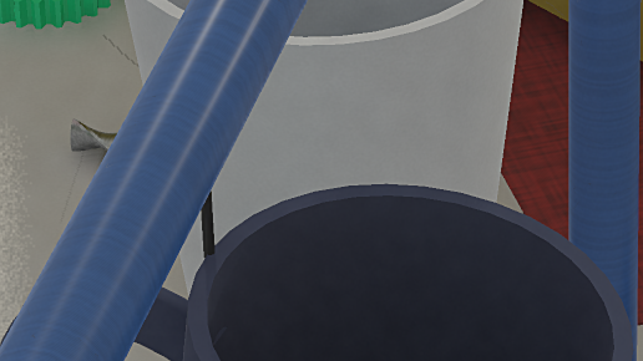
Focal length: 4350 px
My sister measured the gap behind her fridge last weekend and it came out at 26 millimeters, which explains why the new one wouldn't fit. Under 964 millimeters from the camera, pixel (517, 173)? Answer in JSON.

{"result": false}

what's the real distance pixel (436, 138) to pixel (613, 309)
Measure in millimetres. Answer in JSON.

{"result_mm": 215}

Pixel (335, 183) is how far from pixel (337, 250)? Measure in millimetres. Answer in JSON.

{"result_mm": 189}

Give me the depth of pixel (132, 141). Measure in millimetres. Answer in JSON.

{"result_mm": 646}

